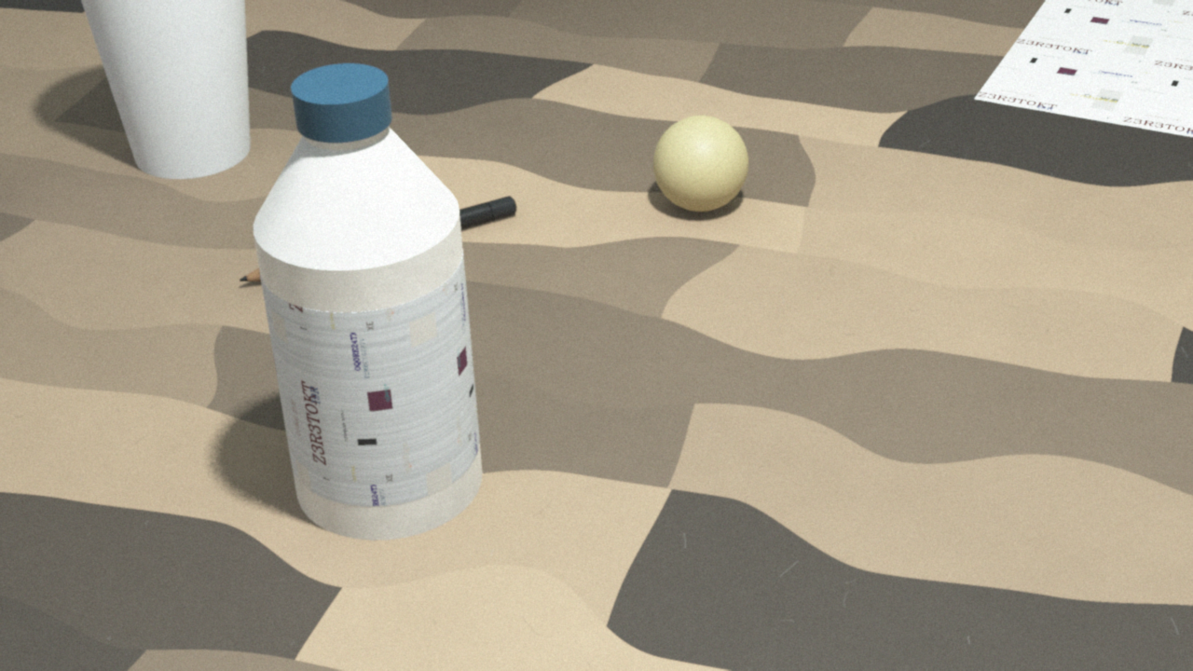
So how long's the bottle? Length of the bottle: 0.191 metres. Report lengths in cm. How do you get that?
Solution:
True size = 19.1 cm (from the question)
There's nothing to calculate: the length is 19.1 cm.
